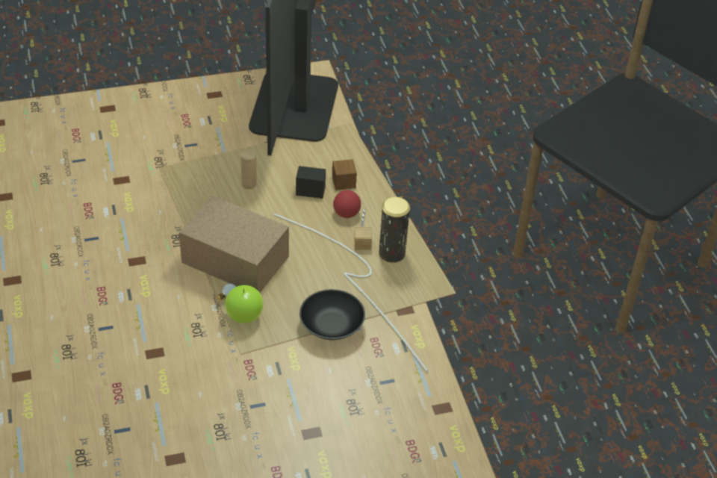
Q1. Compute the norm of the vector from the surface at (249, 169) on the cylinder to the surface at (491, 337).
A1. Approximately 1.13 metres.

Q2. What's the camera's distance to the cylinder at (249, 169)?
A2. Approximately 2.55 metres.

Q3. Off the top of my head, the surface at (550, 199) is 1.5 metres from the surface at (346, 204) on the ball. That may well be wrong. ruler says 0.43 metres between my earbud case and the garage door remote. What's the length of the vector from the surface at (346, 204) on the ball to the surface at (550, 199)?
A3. Approximately 1.46 metres.

